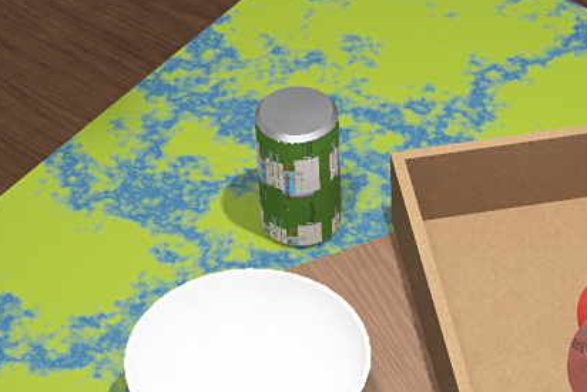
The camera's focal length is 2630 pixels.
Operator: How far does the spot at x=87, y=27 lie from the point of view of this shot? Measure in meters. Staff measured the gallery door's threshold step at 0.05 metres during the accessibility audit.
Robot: 3.47 metres.
